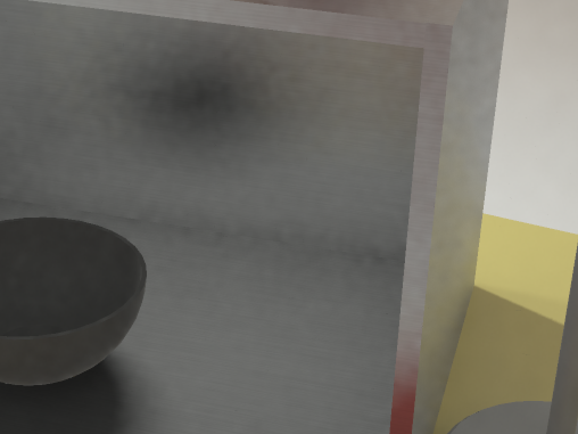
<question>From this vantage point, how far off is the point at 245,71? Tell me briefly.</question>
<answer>The camera sees the point at 245,71 at a depth of 95.2 cm.</answer>
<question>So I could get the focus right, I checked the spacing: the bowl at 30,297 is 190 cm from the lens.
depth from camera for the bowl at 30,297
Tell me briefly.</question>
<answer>The range from the camera to the bowl at 30,297 is 190 cm.</answer>
